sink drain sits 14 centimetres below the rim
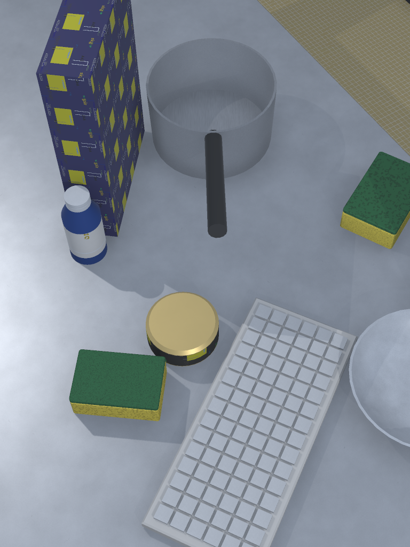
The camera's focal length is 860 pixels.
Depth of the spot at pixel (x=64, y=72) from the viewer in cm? The depth of the spot at pixel (x=64, y=72) is 87.7 centimetres.
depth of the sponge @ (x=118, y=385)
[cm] The distance from the camera to the sponge @ (x=118, y=385) is 95.3 centimetres.
